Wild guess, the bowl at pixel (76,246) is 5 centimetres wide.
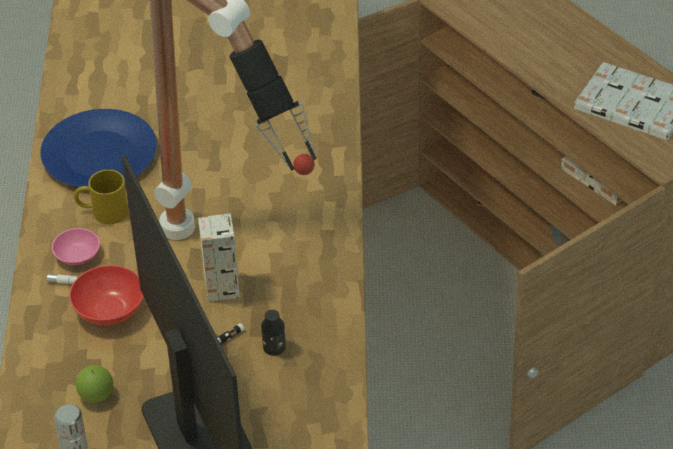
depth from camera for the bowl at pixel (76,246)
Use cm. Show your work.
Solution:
True span ≈ 10.1 cm
Edges: (52, 246), (99, 246)
Span in the image = 99 - 52 = 47 px
Focal length ≈ 2030 px
Distance = focal length × true span / span in the image = 2030 × 10.1 / 47 = 436.2 cm
